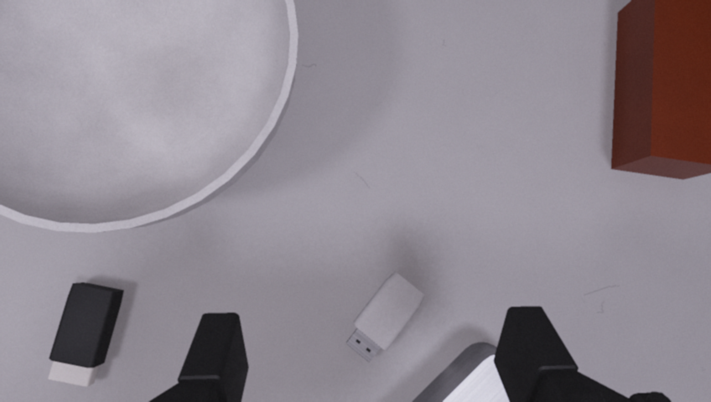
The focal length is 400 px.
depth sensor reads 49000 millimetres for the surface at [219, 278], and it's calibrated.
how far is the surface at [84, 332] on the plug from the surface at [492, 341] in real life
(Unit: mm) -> around 191 millimetres
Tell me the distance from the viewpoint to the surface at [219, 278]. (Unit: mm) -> It looks closer to 198 millimetres, so I'd double-check that 49000 millimetres.
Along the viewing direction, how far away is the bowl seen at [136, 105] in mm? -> around 205 millimetres
